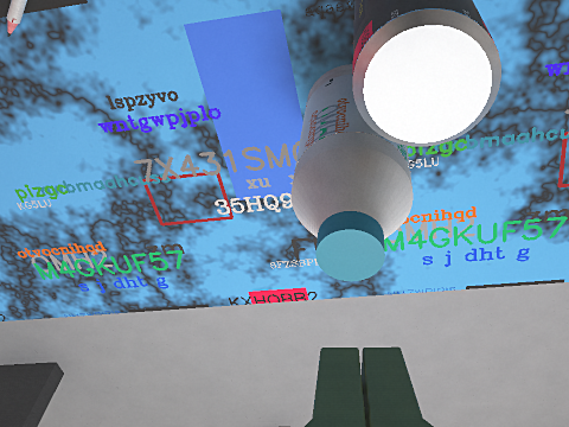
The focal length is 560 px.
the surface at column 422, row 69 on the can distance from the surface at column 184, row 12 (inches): 7.2
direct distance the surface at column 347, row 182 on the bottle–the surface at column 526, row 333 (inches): 49.1
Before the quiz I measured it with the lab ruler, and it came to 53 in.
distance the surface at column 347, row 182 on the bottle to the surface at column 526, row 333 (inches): 53
